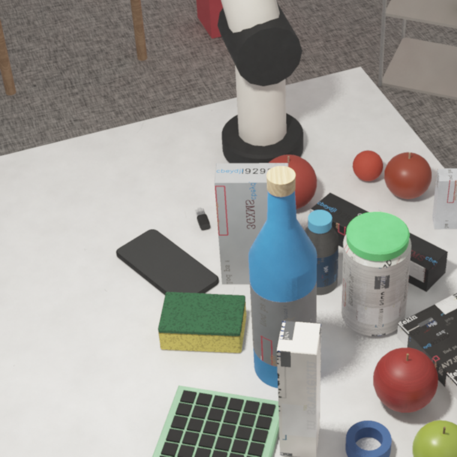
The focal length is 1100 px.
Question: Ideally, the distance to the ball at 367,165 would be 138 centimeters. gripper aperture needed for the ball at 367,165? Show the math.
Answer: Depth ≈ 158.2 cm
Opposite edges: (352, 165), (382, 165)
Span in pixels = 382 - 352 = 30 px
Actual span = depth × span in pixels / focal length = 158.2 × 30 / 1100 = 4.3 cm
